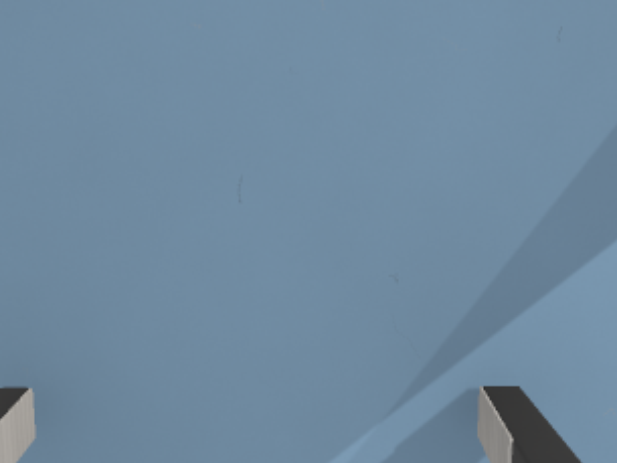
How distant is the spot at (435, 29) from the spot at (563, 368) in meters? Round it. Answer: Approx. 0.07 m.
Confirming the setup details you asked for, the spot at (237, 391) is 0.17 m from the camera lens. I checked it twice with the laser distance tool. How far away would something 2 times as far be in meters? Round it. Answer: 0.34 m.
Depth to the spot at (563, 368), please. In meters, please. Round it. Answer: Approx. 0.17 m.
